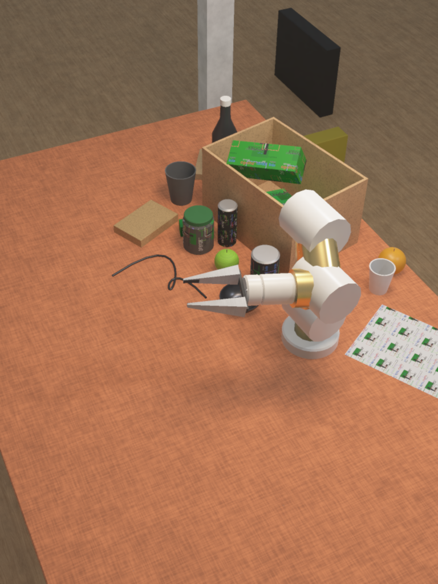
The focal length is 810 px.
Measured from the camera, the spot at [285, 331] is 1.98 metres away.
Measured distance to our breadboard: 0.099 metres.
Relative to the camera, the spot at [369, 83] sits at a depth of 4.8 metres.
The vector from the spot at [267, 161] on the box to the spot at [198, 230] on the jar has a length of 0.26 metres.
